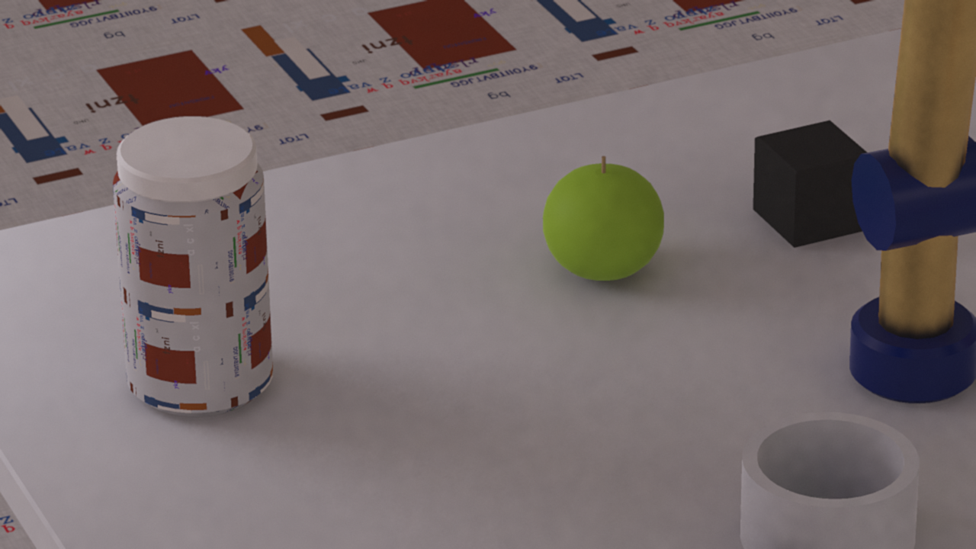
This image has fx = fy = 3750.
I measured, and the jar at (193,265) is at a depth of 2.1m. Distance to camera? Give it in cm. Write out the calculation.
Distance from the camera = 210.0 cm (as stated)
There's nothing to calculate: the depth is 210.0 cm.
